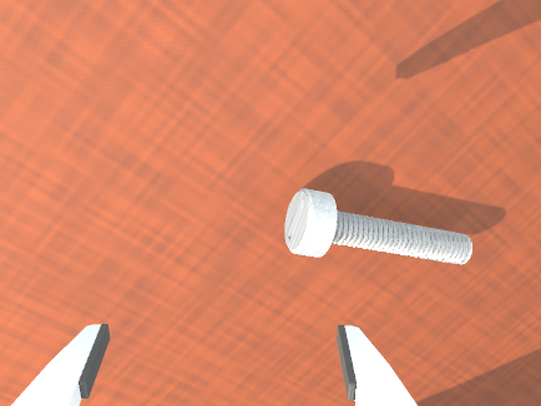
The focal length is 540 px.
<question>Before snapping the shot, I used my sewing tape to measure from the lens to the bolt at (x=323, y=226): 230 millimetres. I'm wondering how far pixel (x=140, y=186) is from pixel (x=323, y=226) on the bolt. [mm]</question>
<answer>81 mm.</answer>
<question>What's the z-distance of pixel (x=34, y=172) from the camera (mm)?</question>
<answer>222 mm.</answer>
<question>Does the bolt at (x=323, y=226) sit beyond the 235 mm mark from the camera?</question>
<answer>No.</answer>
